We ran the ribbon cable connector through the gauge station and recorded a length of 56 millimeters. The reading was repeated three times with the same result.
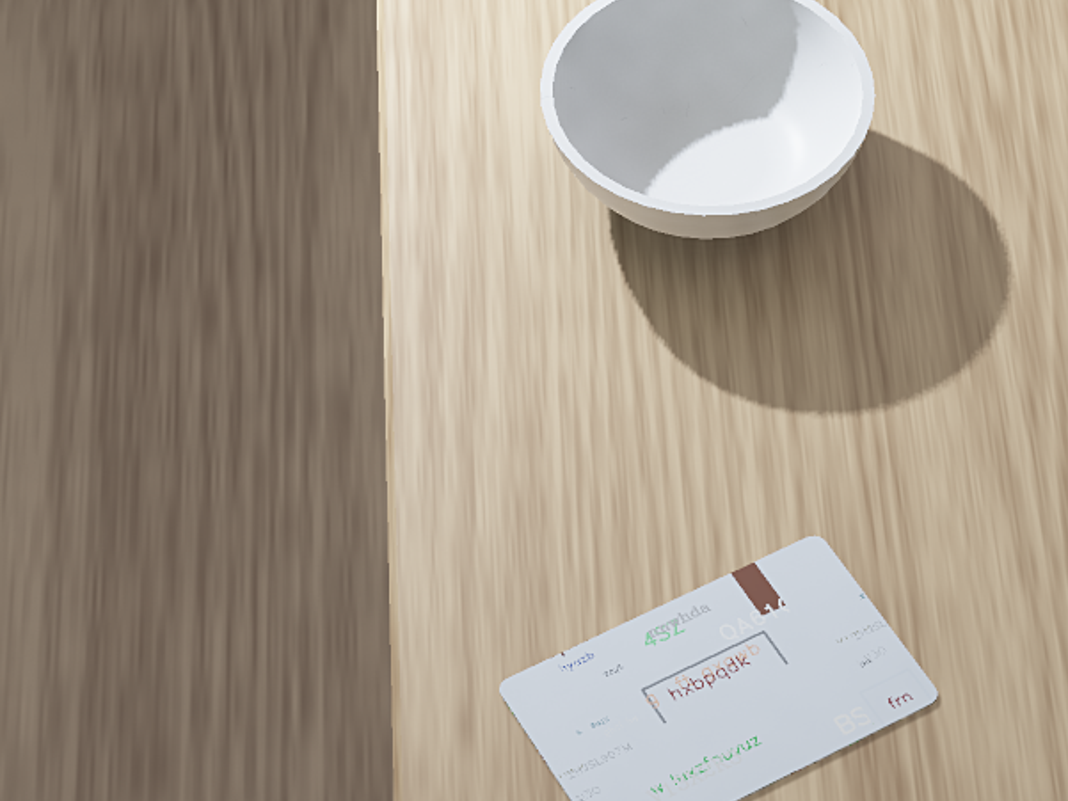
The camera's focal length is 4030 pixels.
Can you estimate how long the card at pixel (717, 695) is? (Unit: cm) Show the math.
Depth ≈ 91.4 cm
Edges: (554, 773), (877, 612)
Apparent size = √((877 − 554)² + (773 − 612)²) = 361 px
Actual size = depth × apparent size ÷ focal length = 91.4 × 361 ÷ 4030 = 8.2 cm
